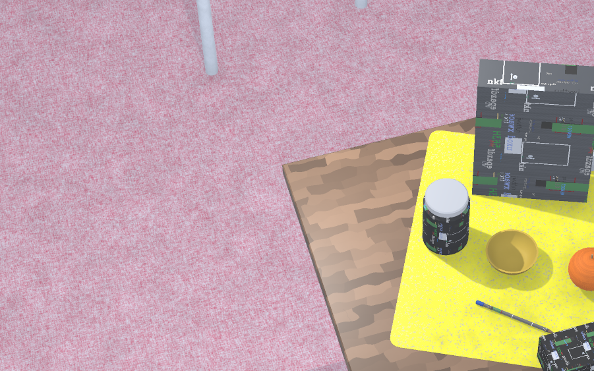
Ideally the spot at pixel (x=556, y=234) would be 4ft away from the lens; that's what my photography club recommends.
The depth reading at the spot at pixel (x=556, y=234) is 11ft.
